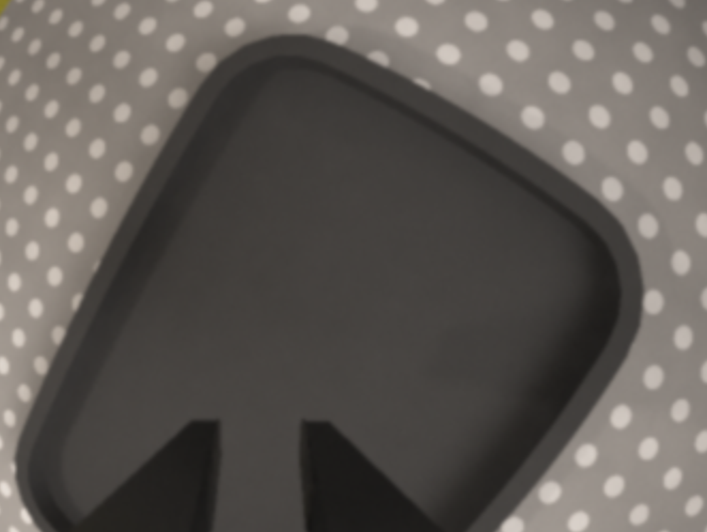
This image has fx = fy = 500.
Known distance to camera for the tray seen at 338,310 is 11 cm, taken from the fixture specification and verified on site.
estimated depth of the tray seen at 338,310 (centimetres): 11
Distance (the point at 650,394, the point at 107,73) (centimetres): 16
